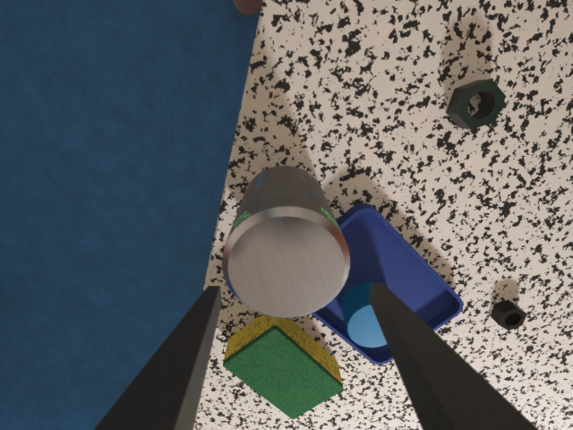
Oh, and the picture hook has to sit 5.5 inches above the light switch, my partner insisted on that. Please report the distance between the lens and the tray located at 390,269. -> 11.6 inches
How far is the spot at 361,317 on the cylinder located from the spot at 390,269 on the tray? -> 2.3 inches
